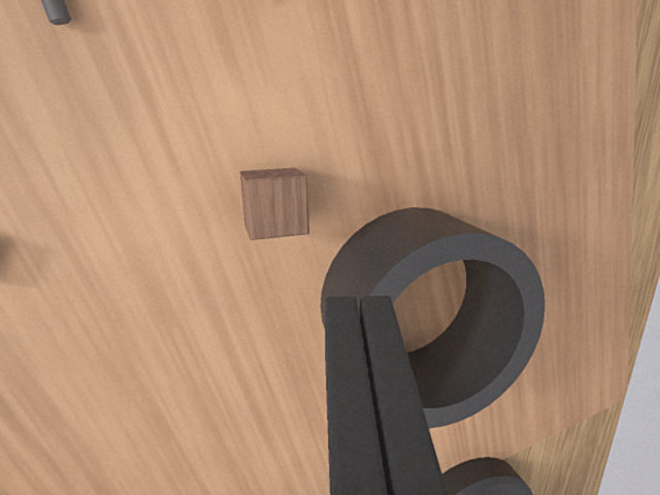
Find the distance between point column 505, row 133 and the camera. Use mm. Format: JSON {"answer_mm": 224}
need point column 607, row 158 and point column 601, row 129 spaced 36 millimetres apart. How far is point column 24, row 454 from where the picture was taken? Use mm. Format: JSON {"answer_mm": 204}
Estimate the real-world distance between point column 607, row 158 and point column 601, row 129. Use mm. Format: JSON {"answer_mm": 19}
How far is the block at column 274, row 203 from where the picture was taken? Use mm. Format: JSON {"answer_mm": 174}
